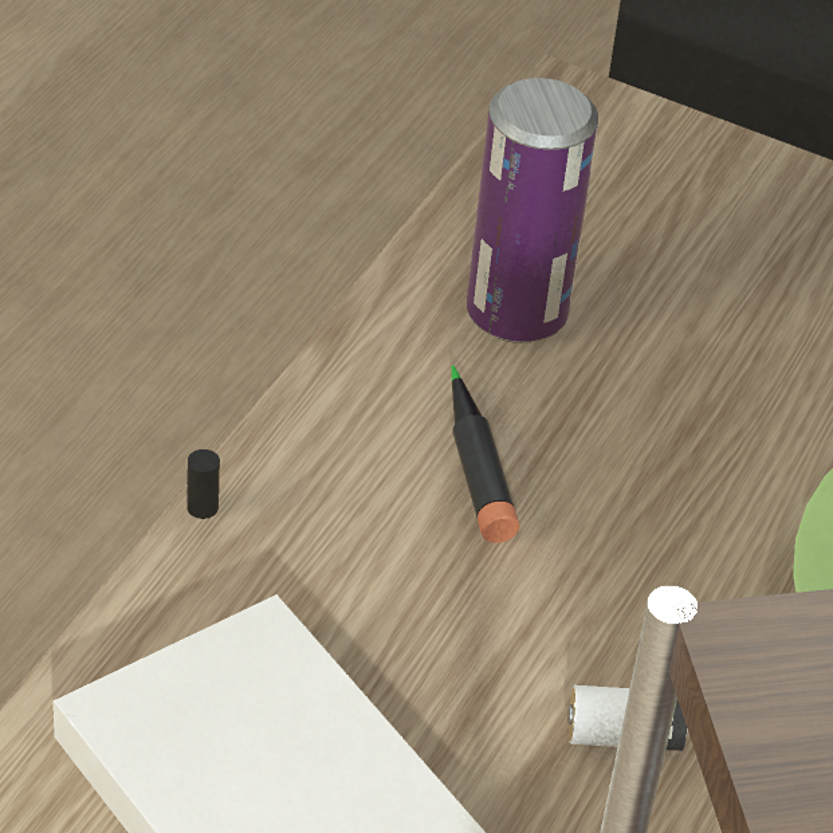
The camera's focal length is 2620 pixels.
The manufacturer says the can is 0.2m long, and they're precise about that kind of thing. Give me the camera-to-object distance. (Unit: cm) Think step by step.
Actual span = 20.0 cm (as stated)
Edge pixels: (515, 342), (548, 80)
Apparent span = √((548 - 515)² + (342 - 80)²) = 264 px
Depth = focal length · actual span / apparent span = 2620 · 20.0 / 264 = 198.5 cm
